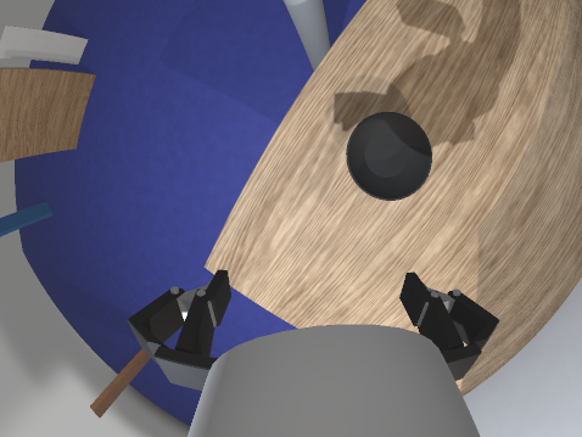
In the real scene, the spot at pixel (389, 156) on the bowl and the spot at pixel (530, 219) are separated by 13.9 inches, point to point.
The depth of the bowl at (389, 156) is 13.6 inches.
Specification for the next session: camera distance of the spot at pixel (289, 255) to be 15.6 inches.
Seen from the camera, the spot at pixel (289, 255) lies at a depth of 17.2 inches.
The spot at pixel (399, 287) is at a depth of 16.1 inches.
